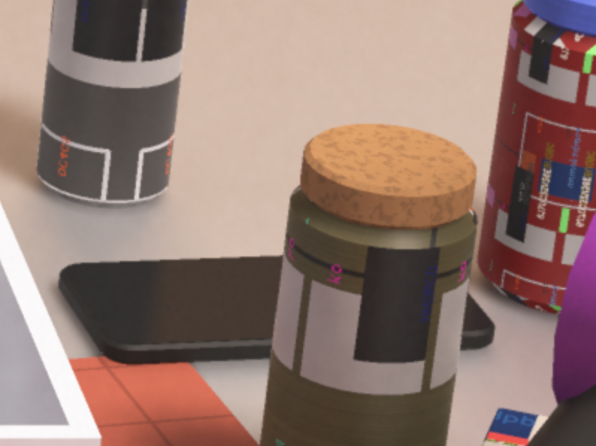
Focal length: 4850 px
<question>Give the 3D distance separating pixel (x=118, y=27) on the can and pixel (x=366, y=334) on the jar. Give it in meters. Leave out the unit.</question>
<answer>0.29</answer>
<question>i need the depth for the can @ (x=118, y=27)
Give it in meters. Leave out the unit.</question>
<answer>1.88</answer>
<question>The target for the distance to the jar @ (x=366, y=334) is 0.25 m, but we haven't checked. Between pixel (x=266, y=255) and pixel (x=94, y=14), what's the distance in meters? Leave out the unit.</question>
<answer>0.12</answer>
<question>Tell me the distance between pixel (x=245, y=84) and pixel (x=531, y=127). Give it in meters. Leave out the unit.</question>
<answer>0.24</answer>
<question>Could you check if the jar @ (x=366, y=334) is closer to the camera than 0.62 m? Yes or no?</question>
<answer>no</answer>
